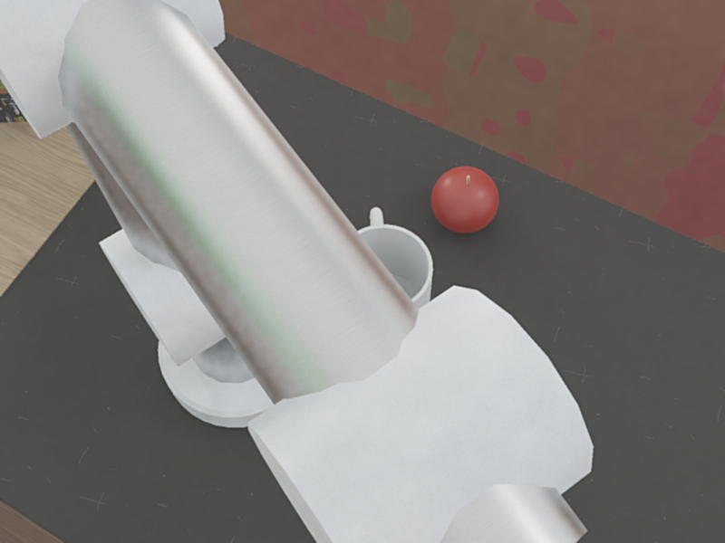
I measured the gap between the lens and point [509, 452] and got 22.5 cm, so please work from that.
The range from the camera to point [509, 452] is 22.5 cm.
